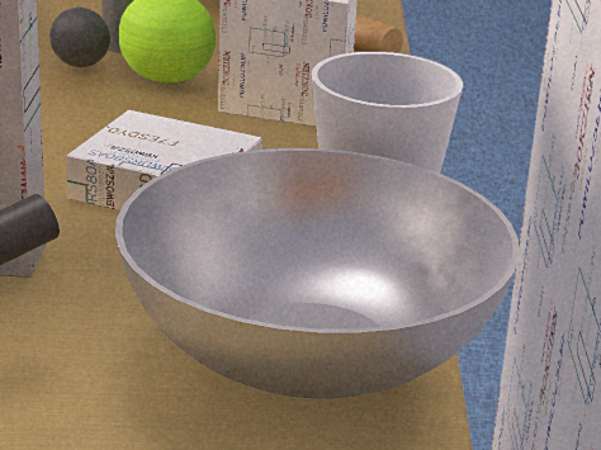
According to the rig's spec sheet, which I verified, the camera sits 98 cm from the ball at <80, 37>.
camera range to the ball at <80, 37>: 98 cm
